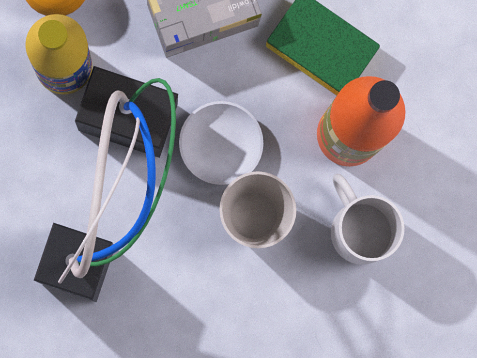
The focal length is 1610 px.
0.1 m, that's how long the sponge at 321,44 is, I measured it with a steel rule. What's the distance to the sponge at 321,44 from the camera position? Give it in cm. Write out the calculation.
True size ≈ 10.0 cm (from the question)
Endpoints: (282, 17), (362, 72)
Size in the image = √((362 − 282)² + (72 − 17)²) = 97 px
Depth = focal length × true size / size in the image = 1610 × 10.0 / 97 = 166.0 cm
